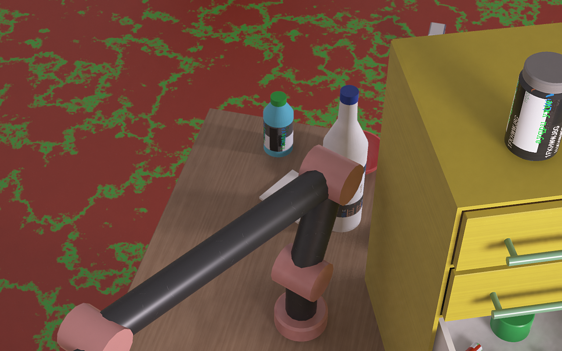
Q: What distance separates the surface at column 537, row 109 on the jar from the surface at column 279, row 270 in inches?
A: ~21.6in
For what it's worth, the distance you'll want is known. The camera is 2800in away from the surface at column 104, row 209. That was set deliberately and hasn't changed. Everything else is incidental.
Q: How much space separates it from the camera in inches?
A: About 110.9in, going by the photo. Is 2800in a typo?
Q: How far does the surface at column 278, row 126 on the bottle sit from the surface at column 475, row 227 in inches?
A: ~30in
